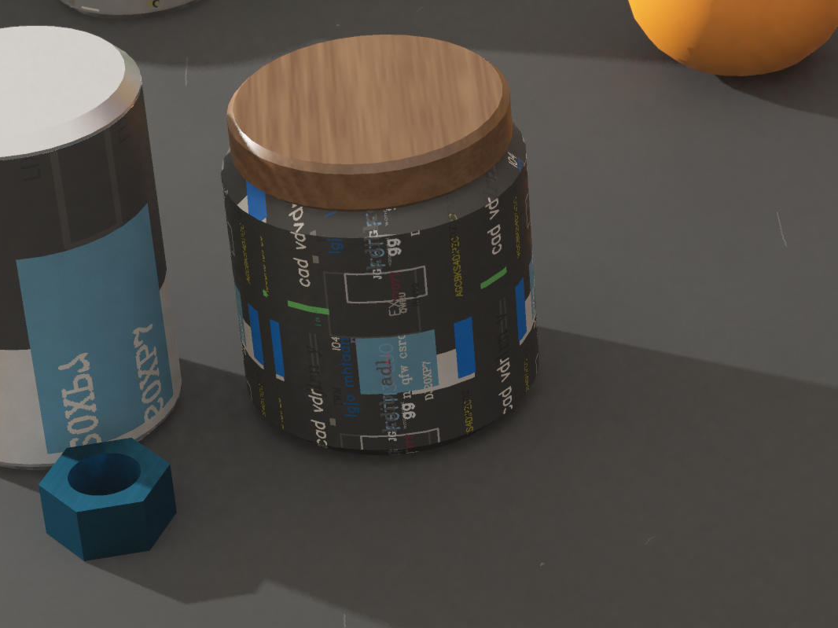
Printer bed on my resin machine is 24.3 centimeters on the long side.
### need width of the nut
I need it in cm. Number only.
3.7

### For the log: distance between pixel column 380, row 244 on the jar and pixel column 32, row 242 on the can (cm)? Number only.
9.6

